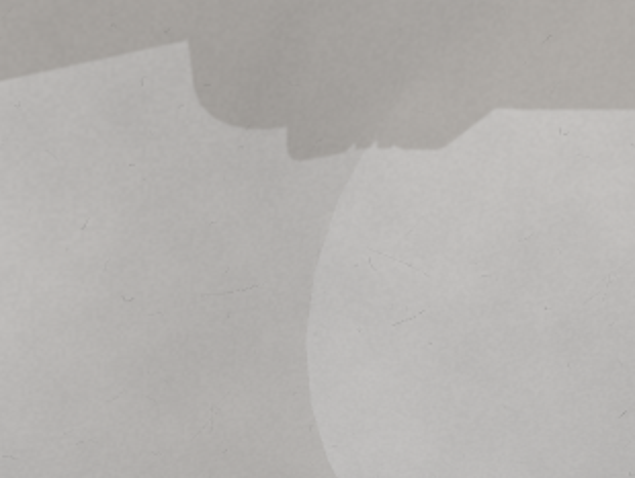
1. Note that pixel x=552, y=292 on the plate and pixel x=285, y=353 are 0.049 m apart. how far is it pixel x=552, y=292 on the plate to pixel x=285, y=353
0.049 m.
